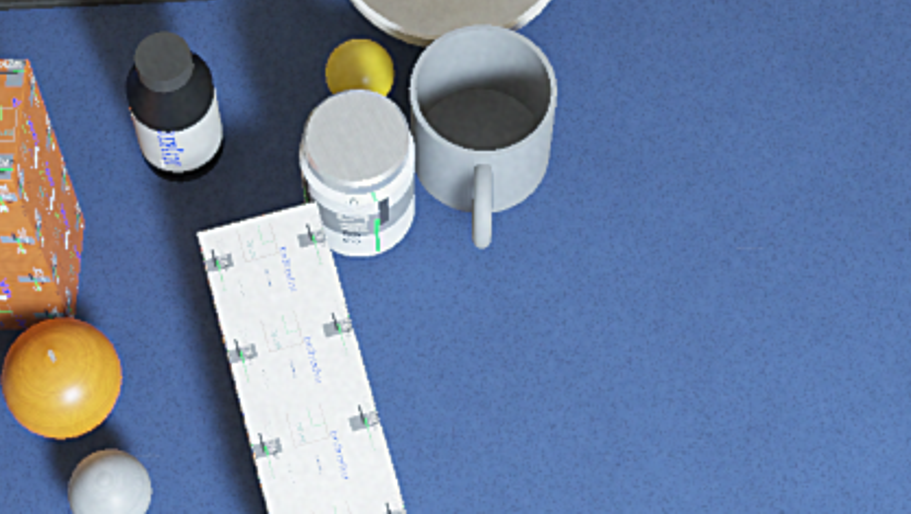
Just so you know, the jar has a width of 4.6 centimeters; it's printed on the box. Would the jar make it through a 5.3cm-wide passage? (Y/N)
Y

